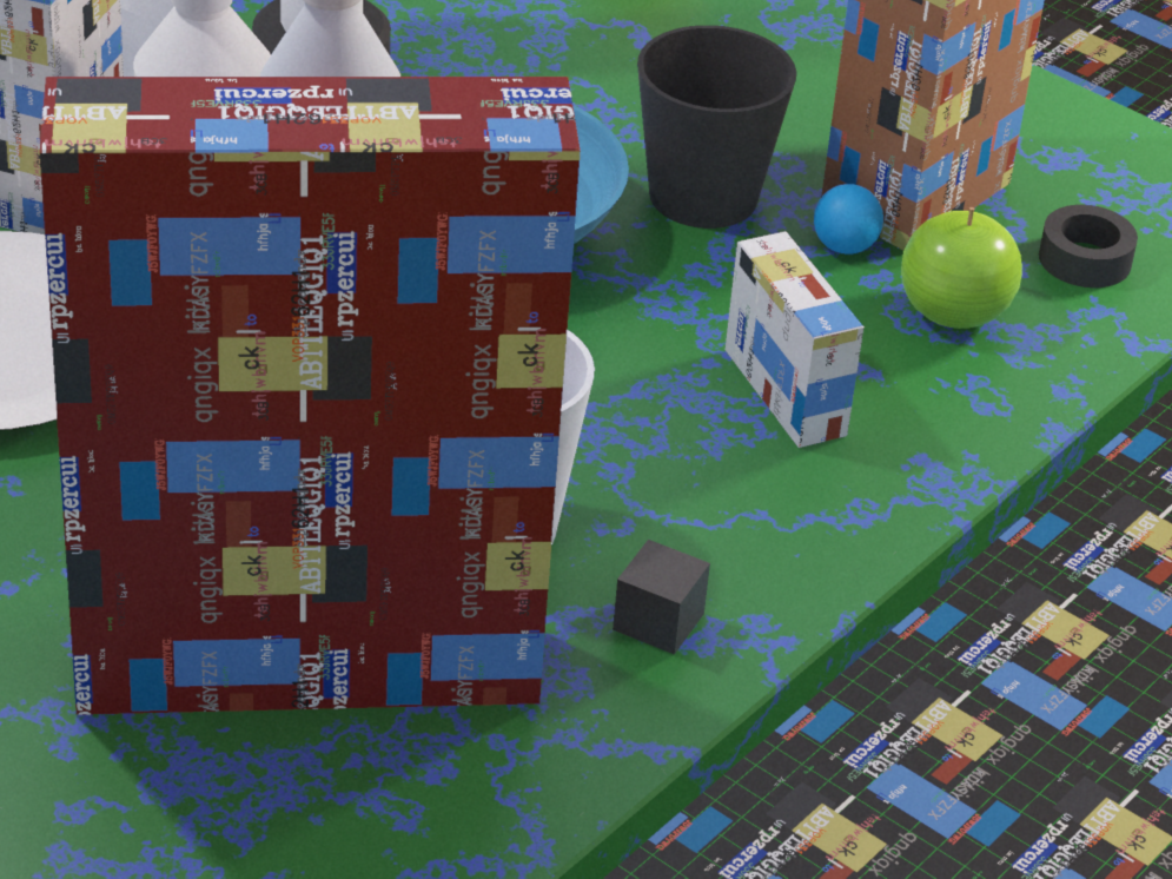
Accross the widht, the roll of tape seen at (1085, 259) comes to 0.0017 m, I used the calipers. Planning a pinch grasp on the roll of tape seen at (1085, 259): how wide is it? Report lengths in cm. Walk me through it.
0.0017 m can't be right, so I'll go by the picture.
Distance ≈ 157.8 cm
Opposite edges: (1041, 237), (1133, 255)
Span in pixels = √((1133 − 1041)² + (255 − 237)²) = 94 px
Focal length ≈ 2960 px
True span = distance × span in pixels / focal length = 157.8 × 94 / 2960 = 5.0 cm
